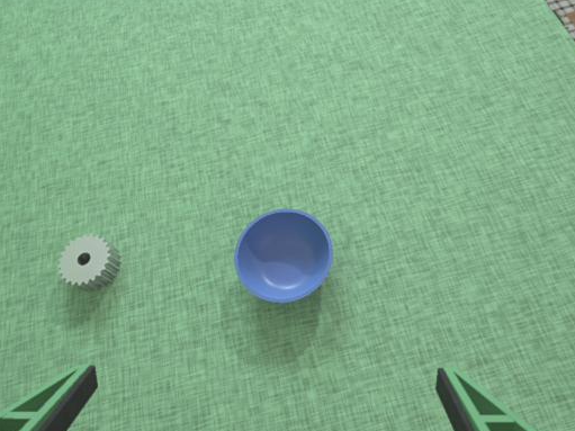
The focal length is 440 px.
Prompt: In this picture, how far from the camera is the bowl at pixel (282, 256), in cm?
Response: 37.8

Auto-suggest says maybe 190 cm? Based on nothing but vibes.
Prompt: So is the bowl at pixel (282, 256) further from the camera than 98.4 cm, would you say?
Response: No.

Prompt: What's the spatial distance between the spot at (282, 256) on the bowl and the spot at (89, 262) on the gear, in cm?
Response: 16.7

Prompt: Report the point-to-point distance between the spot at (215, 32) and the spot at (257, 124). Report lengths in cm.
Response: 14.7

